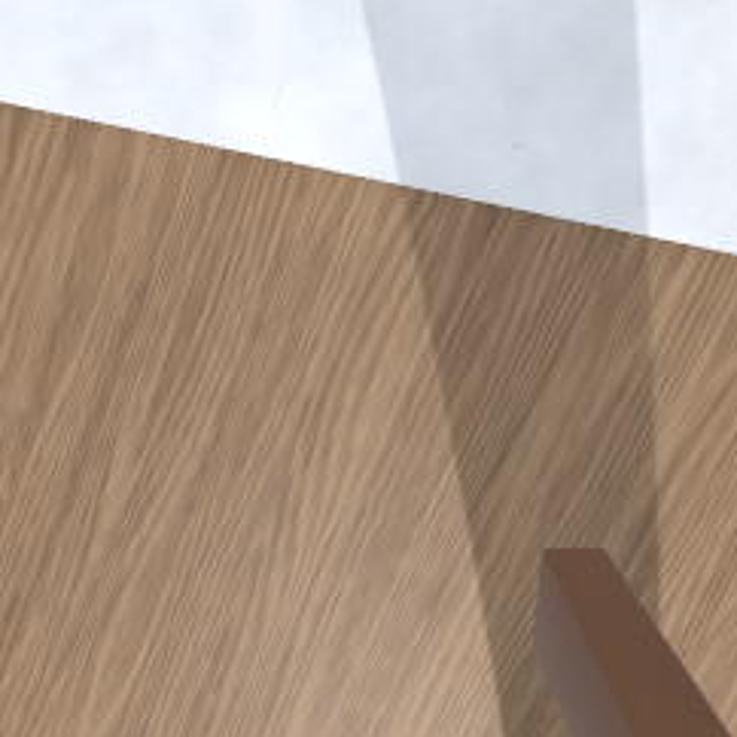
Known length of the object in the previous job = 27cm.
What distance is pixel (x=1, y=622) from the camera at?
47cm
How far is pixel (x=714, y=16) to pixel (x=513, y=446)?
18cm
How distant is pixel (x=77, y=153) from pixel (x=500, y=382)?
19cm
